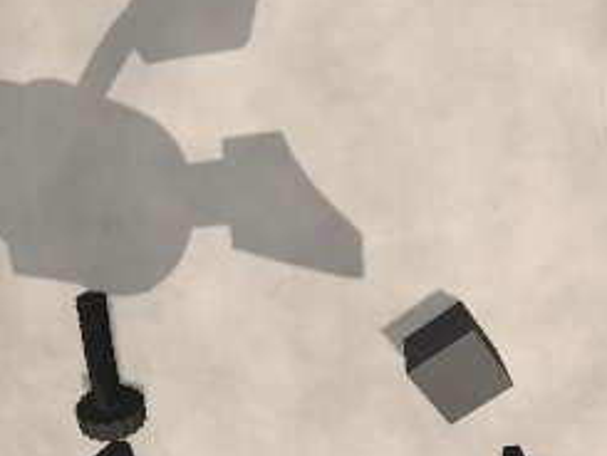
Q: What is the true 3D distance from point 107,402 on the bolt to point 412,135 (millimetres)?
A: 189 mm
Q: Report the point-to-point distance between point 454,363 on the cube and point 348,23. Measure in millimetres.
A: 145 mm
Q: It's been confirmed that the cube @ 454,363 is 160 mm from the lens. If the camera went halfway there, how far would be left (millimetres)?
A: 80 mm
